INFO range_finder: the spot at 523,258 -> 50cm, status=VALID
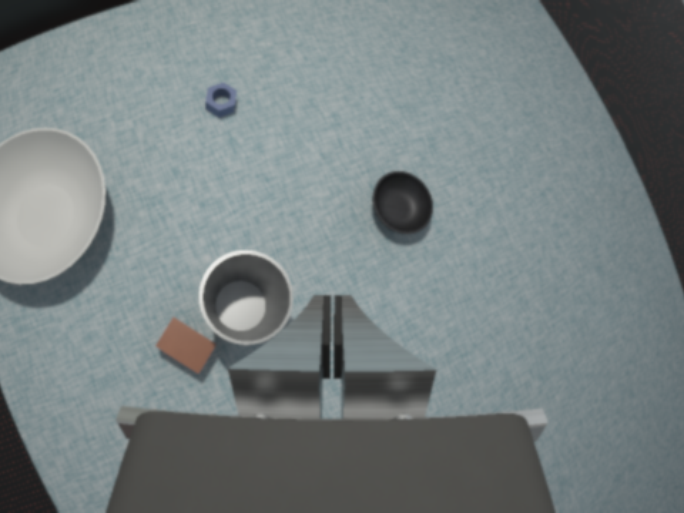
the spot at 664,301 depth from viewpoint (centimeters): 57.5
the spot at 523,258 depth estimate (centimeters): 50
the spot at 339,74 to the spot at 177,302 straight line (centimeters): 30.4
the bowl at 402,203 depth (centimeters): 46.3
